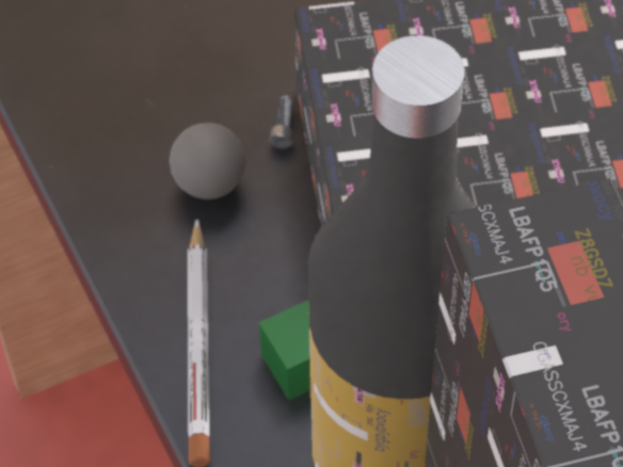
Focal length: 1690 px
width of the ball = 3.9 centimeters.
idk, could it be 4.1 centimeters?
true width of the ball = 3.9 centimeters.
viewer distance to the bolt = 91.6 centimeters.
